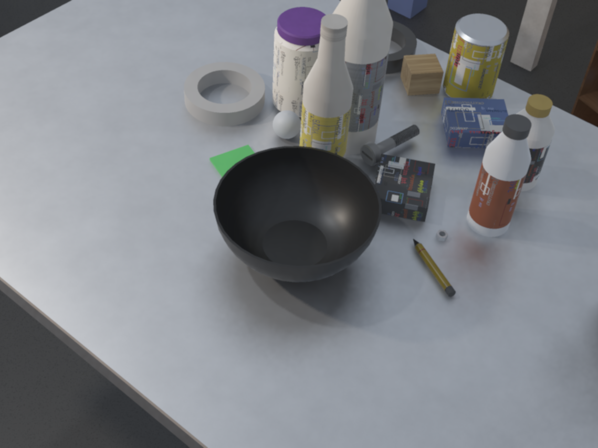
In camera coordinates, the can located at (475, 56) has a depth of 1176 mm.
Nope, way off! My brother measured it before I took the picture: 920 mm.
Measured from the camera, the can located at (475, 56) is 920 mm away.
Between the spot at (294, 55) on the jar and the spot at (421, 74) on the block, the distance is 162 mm.
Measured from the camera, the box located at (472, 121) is 918 mm away.
